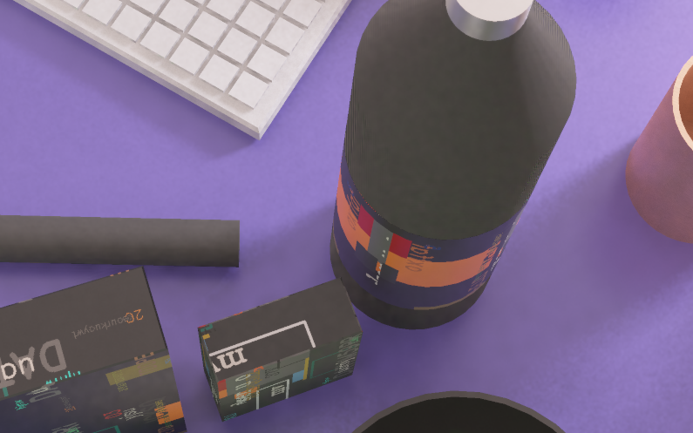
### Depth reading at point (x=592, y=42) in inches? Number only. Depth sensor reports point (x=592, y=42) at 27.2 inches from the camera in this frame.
27.2

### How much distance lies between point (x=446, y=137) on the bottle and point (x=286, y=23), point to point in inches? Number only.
8.9

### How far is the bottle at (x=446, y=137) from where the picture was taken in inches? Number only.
18.2

